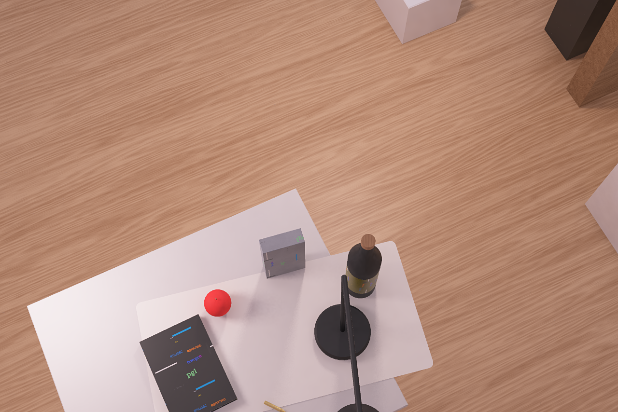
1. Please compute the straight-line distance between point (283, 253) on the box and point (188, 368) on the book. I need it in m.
About 0.35 m, straight-line.
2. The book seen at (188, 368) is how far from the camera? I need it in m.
Maybe 1.87 m.
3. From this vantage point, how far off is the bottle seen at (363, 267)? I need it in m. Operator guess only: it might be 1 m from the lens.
1.76 m from the camera.
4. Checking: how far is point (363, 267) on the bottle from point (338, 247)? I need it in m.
My estimate is 1.07 m.
